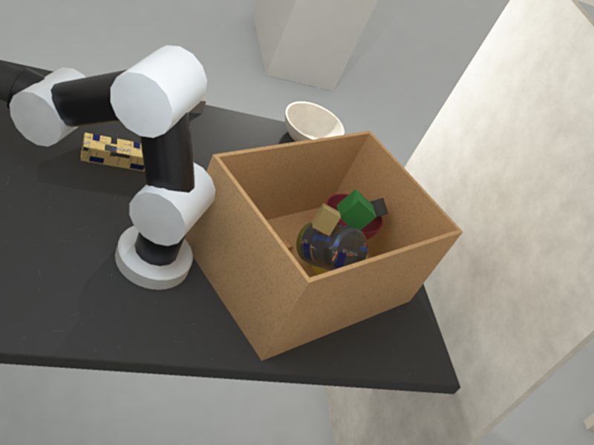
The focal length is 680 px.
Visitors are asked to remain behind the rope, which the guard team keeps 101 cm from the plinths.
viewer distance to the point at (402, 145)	347 cm
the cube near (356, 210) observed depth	128 cm
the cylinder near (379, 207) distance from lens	137 cm
